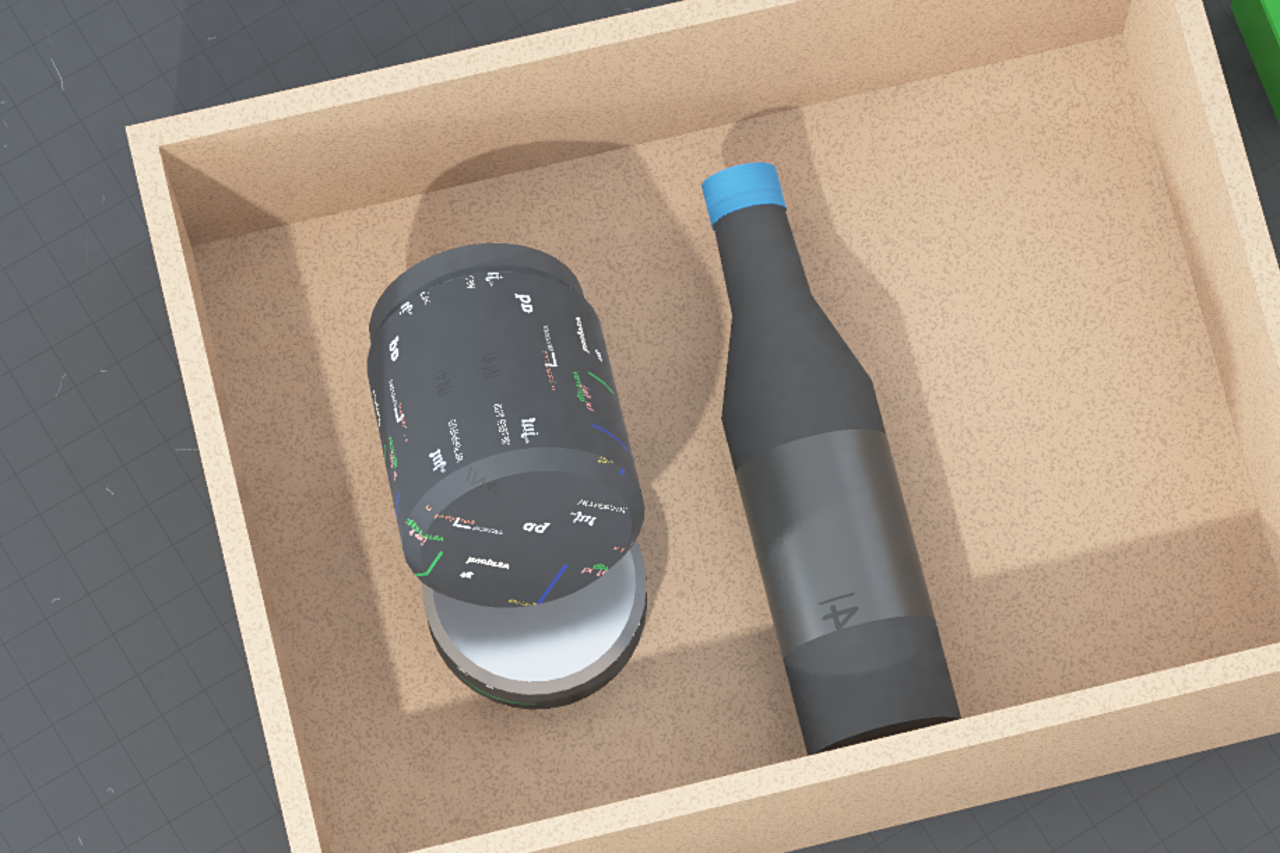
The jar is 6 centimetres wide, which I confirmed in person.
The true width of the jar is 6 centimetres.
